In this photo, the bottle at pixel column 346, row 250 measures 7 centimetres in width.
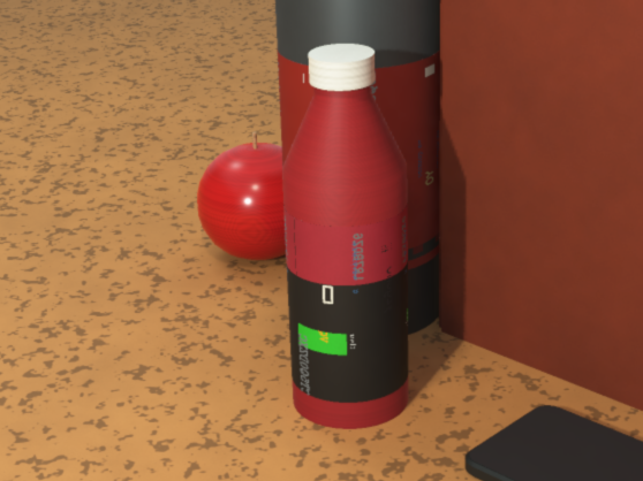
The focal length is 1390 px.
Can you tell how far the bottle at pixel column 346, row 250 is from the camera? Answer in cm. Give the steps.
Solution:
Actual size = 7.0 cm (given)
Opposite edges: (285, 238), (407, 234)
Size in the image = sqrt((407 - 285)^2 + (238 - 234)^2) = 122 px
Distance from the camera = focal length * actual size / size in the image = 1390 * 7.0 / 122 = 79.8 cm
